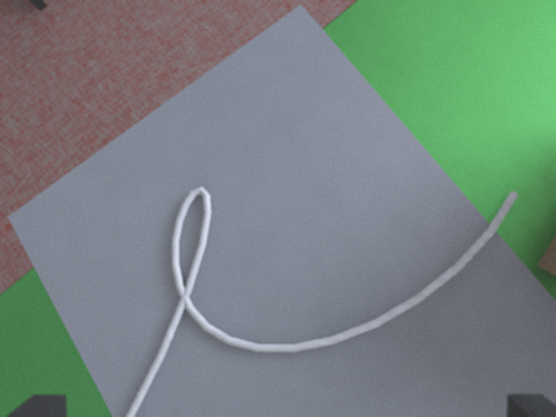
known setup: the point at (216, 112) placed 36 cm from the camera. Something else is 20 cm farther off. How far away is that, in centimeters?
56
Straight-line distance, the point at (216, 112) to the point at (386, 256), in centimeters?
17.4
